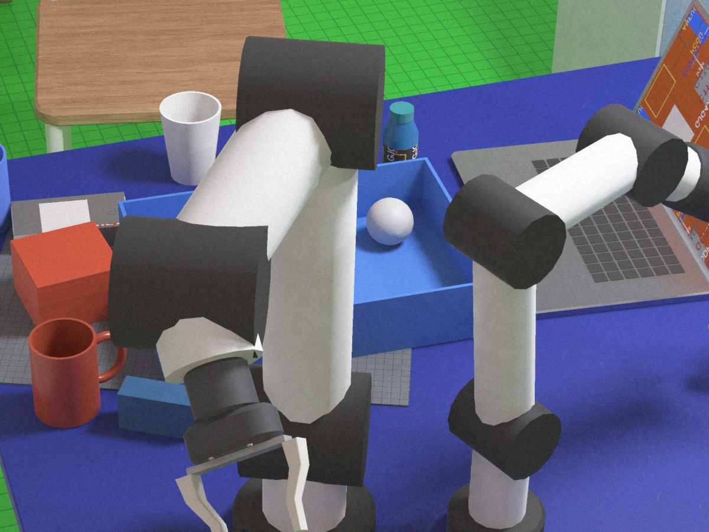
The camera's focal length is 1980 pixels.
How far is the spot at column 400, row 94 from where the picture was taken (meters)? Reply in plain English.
Looks like 4.2 m.

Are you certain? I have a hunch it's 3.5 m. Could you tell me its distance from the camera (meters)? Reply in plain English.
4.2 m.

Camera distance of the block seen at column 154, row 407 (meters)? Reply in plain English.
Approximately 2.1 m.

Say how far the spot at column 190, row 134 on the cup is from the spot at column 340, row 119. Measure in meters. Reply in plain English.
~0.8 m

